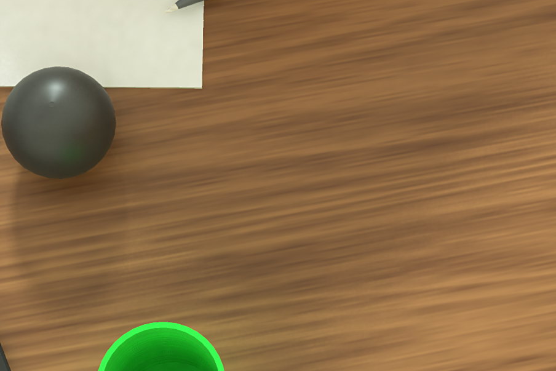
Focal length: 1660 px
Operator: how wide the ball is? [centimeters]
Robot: 6.5
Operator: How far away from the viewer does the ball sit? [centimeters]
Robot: 95.5
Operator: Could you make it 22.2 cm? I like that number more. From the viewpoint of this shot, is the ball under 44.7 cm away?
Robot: no
